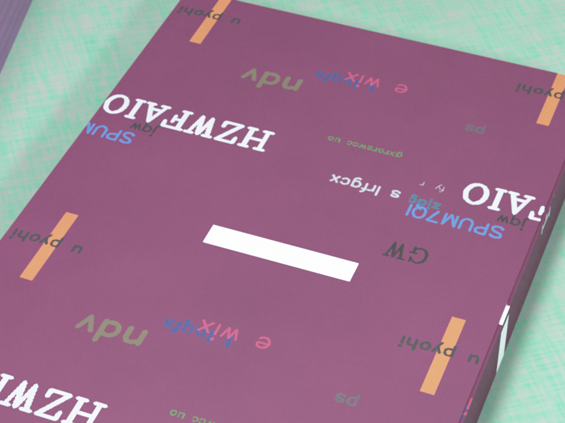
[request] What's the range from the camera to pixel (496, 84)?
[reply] ~56.3 centimeters
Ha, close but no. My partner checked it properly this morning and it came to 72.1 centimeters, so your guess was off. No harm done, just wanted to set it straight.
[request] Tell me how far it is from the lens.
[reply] 72.1 centimeters
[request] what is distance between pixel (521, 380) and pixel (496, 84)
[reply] ~15.1 centimeters
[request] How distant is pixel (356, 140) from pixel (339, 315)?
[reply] ~10.2 centimeters
